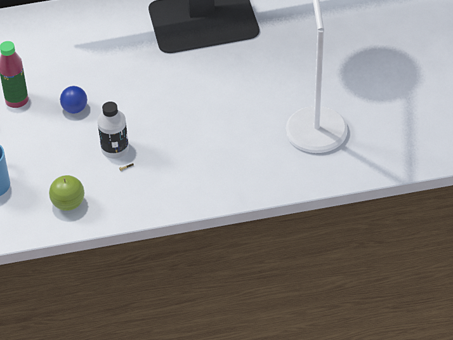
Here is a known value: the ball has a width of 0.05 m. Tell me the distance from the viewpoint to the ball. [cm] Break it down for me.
Physical span ≈ 5.0 cm (given)
Endpoints: (64, 108), (82, 90)
Span in the image = sqrt((82 - 64)^2 + (108 - 90)^2) = 25 px
Focal length ≈ 1590 px
Depth = focal length * physical span / span in the image = 1590 * 5.0 / 25 = 318.0 cm
